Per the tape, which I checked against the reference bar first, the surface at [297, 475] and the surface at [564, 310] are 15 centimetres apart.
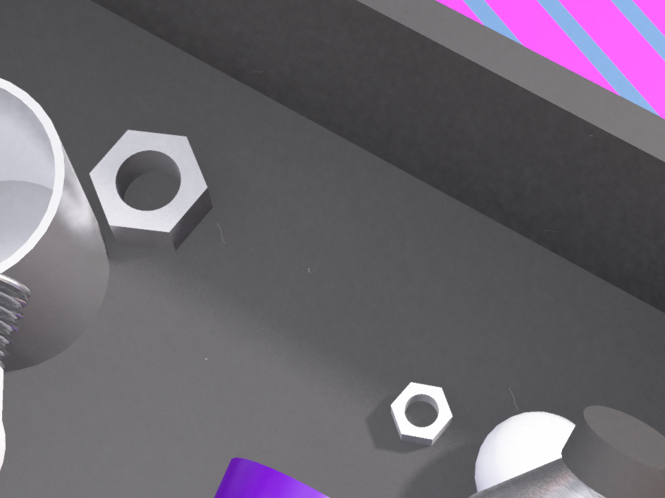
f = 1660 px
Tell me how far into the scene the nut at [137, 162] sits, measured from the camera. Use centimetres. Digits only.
80.9
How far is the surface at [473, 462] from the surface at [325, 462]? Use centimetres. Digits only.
6.9
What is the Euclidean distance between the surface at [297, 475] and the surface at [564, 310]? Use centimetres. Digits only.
15
